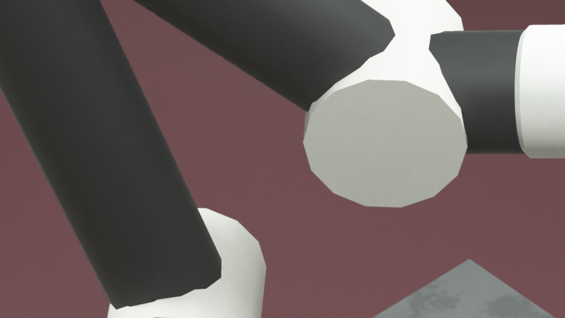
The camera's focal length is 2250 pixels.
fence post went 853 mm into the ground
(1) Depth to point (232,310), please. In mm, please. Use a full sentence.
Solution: Point (232,310) is at a depth of 1137 mm.
